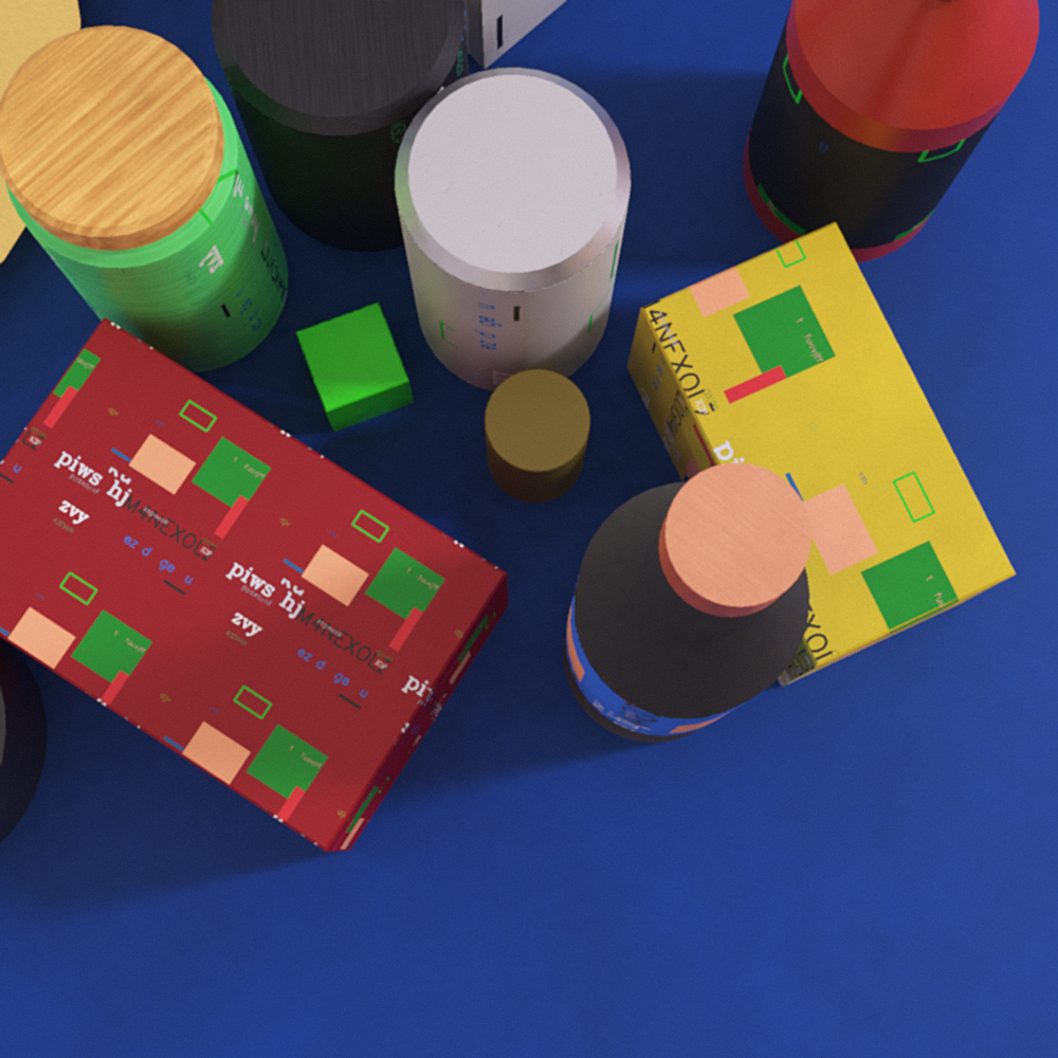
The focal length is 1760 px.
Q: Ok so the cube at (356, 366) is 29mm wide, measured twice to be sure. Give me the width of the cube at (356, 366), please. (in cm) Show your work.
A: Physical size ≈ 2.9 cm (your figure)
No estimate is needed, so the answer is 2.9 cm.
